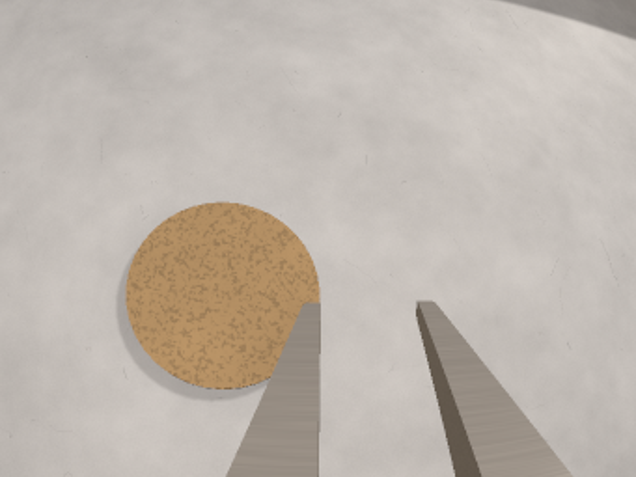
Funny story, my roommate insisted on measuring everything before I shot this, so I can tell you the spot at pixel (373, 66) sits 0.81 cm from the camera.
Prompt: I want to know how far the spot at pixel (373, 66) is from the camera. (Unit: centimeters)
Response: It looks closer to 29 cm, so I'd double-check that 0.81 cm.

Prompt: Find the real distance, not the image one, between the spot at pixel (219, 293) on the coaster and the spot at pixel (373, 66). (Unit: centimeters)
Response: approx. 19 cm

